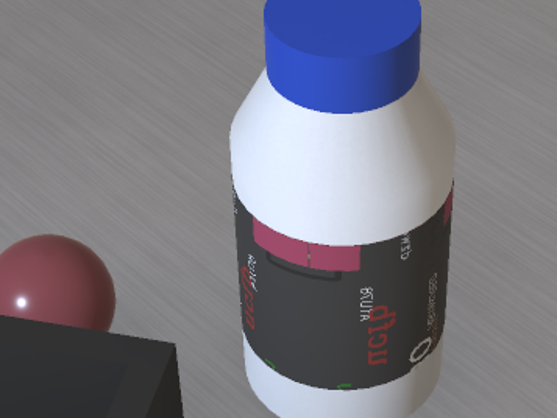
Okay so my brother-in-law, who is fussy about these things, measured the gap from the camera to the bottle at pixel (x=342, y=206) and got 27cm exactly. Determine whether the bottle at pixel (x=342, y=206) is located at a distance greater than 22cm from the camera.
yes
